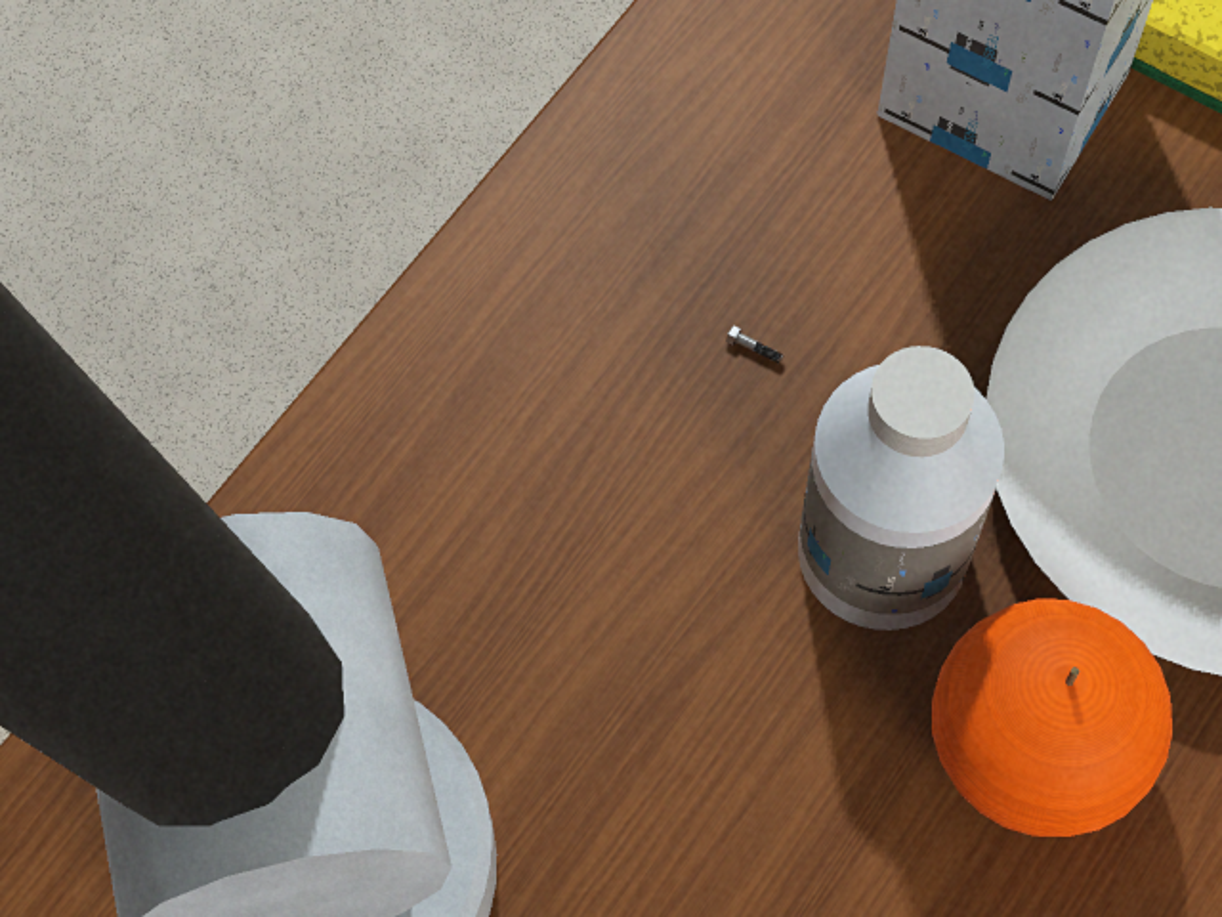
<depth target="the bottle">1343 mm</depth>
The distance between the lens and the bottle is 1343 mm.
